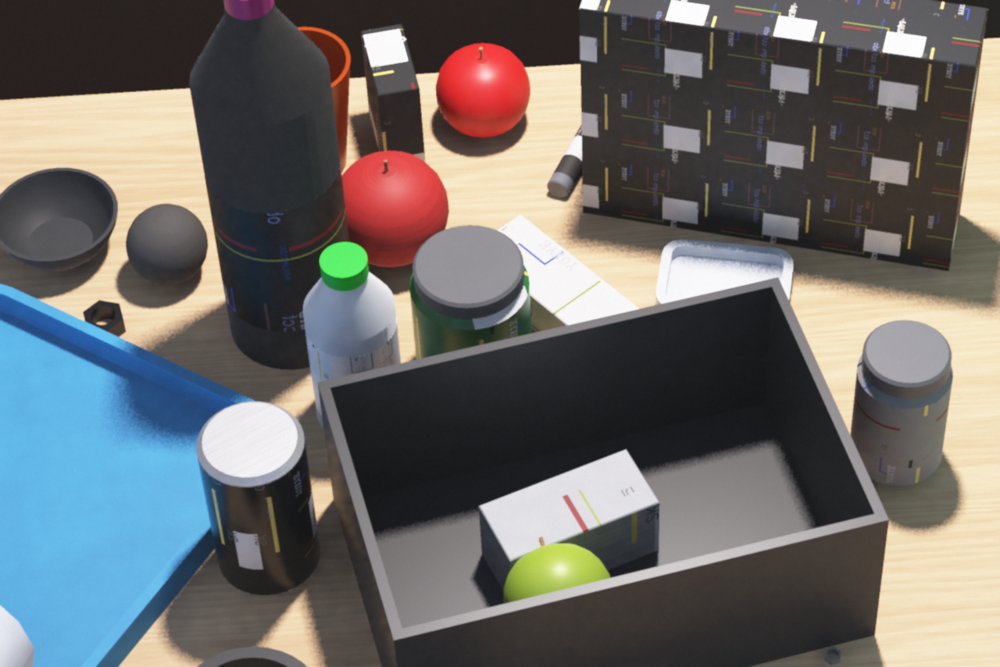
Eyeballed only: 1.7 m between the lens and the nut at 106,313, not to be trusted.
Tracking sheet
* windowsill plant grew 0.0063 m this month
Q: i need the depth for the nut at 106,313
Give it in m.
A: 1.9 m
